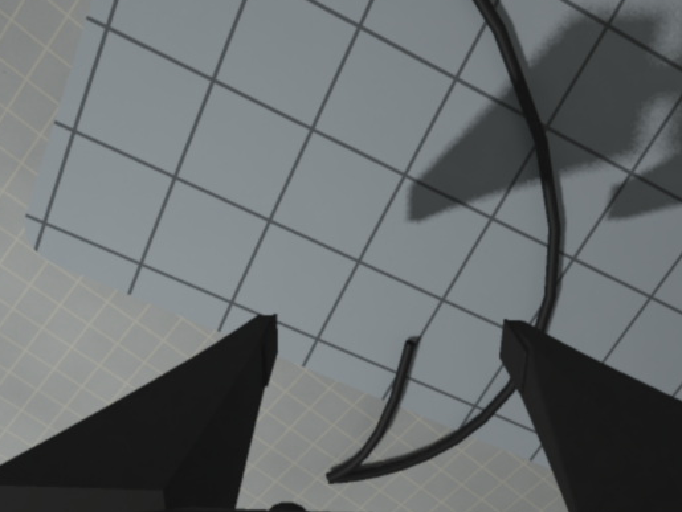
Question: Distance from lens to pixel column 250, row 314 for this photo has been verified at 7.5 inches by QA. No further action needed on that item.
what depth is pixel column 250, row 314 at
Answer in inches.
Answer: 7.5

